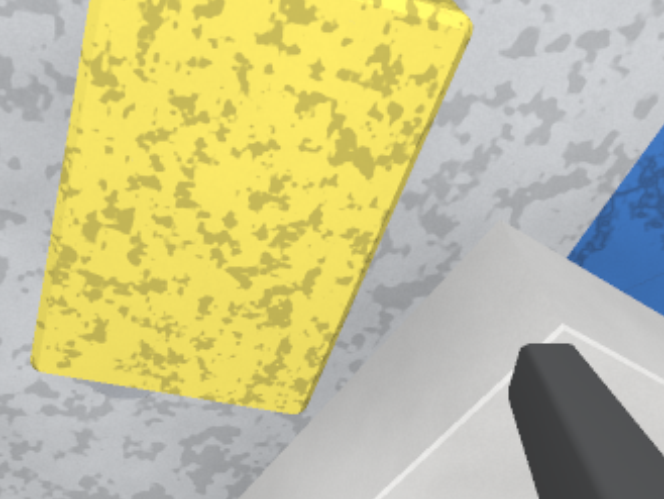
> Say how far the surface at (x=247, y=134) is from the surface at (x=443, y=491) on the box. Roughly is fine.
10 centimeters
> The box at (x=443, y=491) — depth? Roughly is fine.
18 centimeters
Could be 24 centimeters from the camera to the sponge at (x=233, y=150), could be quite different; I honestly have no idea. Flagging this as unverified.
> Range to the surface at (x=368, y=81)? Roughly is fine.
13 centimeters
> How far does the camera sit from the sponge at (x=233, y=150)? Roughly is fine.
13 centimeters
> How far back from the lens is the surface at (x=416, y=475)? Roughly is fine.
18 centimeters
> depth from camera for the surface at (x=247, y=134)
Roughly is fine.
13 centimeters
